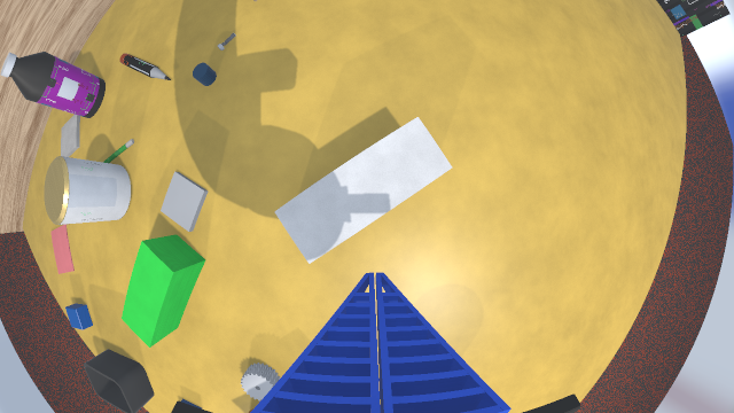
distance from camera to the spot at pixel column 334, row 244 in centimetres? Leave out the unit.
19.5

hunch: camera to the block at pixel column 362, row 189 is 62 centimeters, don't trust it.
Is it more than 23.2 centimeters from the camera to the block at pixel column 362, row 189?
Nope

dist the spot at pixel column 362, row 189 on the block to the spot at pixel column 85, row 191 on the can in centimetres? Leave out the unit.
29.6

